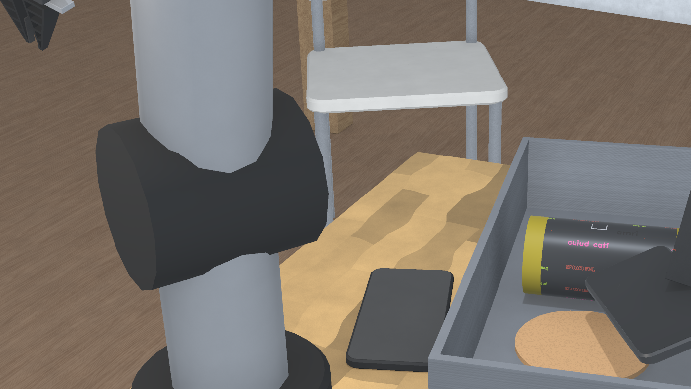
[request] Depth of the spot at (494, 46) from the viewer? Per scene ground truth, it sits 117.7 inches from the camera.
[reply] 117.7 inches.
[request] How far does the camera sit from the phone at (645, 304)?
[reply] 20.3 inches.
